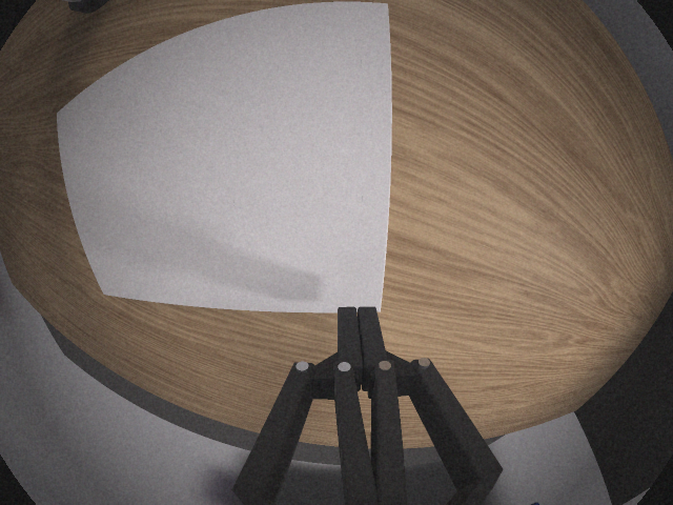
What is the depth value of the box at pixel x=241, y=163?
Approximately 0.102 m.
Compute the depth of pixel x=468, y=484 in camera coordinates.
Approximately 0.04 m.
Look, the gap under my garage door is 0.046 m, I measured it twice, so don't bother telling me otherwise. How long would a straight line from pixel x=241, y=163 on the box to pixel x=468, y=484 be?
Approximately 0.15 m.
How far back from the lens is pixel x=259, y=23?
Approximately 0.07 m.
